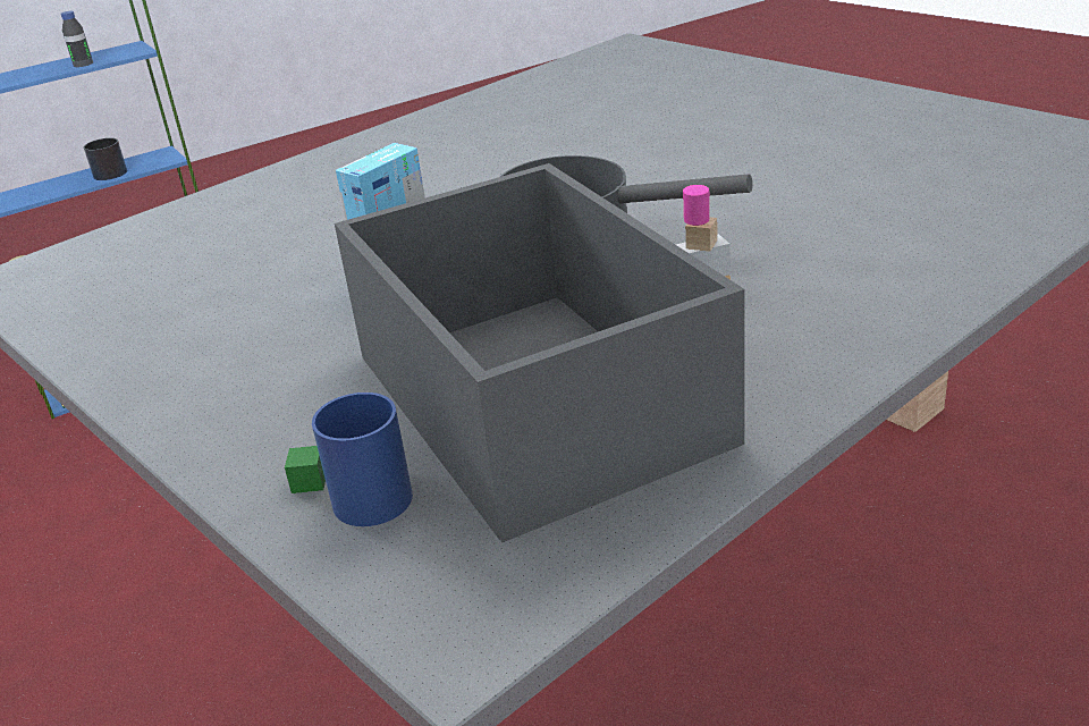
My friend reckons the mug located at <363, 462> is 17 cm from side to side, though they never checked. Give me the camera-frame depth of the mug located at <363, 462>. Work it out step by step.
Physical size ~ 7.2 cm
Edges: (322, 467), (403, 451)
Apparent size = sqrt((403 - 322)**2 + (467 - 451)**2) = 83 px
Focal length ~ 1110 px
Distance from the camera = focal length * physical size / apparent size = 1110 * 7.2 / 83 = 96.3 cm
